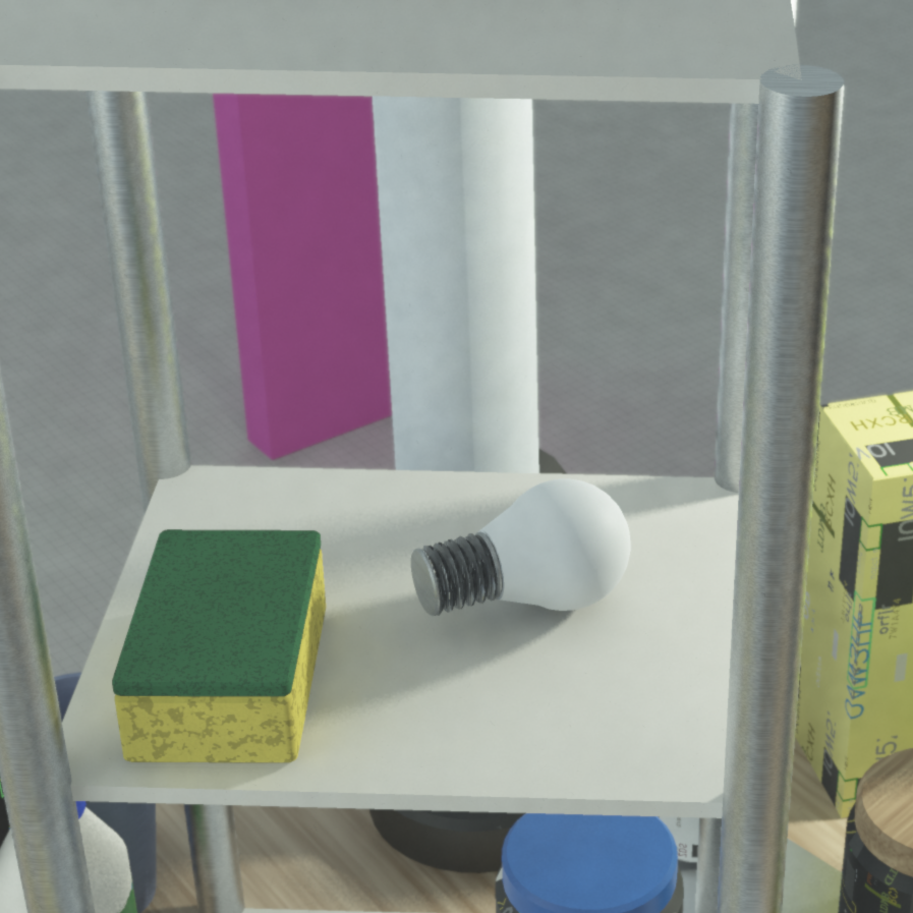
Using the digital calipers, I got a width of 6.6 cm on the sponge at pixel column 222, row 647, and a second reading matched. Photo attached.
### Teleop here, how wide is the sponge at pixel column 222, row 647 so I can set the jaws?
6.6 cm.

